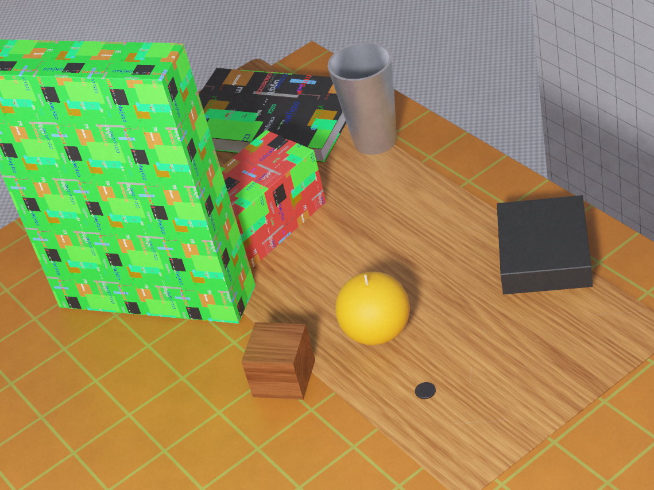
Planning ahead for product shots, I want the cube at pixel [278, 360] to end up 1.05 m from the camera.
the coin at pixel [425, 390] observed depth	1.22 m
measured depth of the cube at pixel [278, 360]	1.22 m
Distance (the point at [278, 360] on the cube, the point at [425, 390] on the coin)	0.13 m
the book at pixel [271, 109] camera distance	1.53 m
